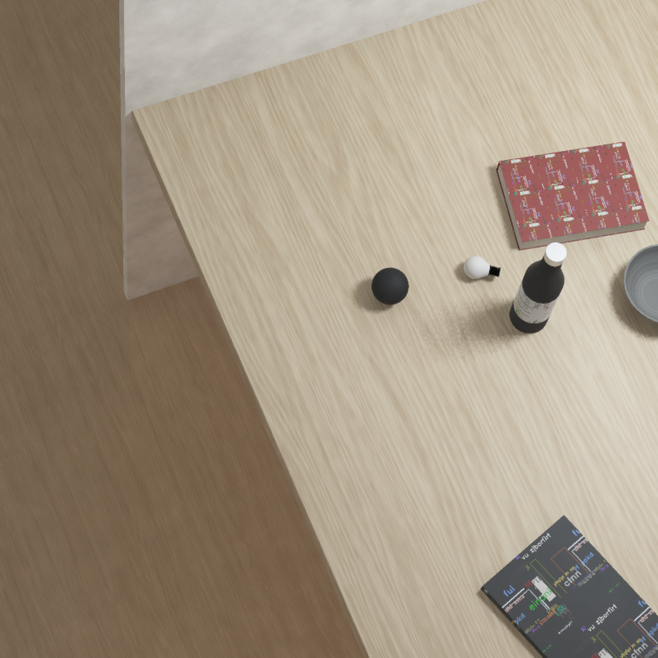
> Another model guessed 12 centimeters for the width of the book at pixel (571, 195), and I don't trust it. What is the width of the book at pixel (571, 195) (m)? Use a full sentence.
The span of the book at pixel (571, 195) from edge to edge is 0.15 m.
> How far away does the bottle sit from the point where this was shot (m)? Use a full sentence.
The bottle has a depth from the camera of 2.98 m.
